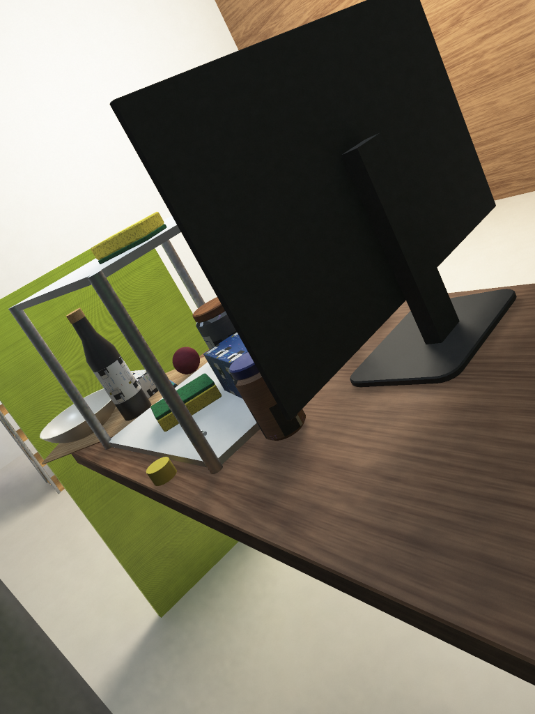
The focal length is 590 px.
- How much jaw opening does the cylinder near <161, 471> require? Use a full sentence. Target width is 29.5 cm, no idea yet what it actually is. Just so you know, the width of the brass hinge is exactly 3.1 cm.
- The true width of the cylinder near <161, 471> is 3.6 cm.
